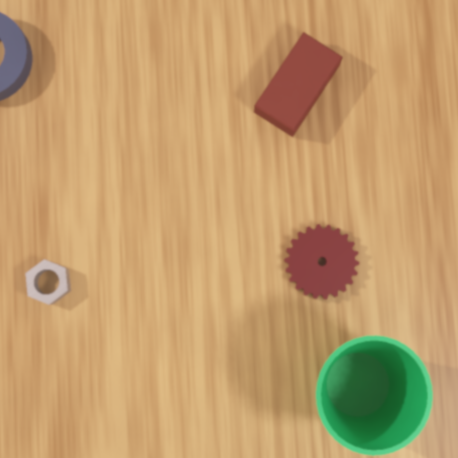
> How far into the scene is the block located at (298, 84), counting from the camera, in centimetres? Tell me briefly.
It's about 66.7 centimeters away.
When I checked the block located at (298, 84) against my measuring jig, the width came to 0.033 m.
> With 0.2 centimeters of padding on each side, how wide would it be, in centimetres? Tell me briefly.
That would be 3.7 centimeters.
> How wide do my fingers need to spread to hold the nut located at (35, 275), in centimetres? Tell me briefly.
3 centimeters
